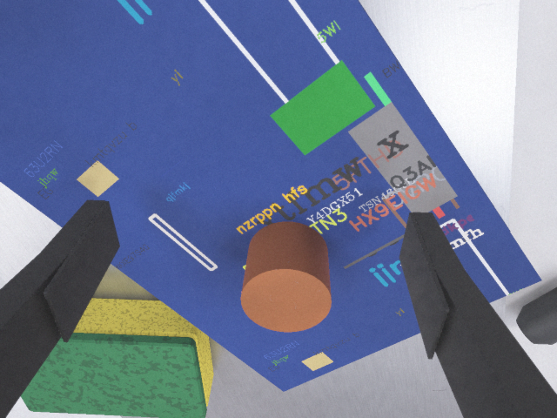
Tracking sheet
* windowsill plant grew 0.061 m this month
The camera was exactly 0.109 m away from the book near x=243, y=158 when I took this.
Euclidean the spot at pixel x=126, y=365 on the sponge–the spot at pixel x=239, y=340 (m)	0.049
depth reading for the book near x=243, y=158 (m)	0.109
